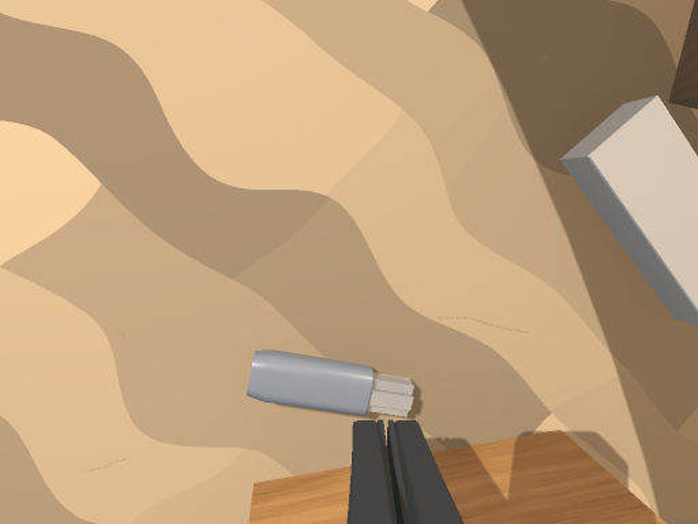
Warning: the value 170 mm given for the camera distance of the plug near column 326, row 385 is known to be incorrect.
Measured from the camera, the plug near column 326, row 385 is 161 mm away.
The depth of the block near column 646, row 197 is 159 mm.
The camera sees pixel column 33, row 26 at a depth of 146 mm.
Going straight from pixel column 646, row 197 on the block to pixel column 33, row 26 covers 200 mm.
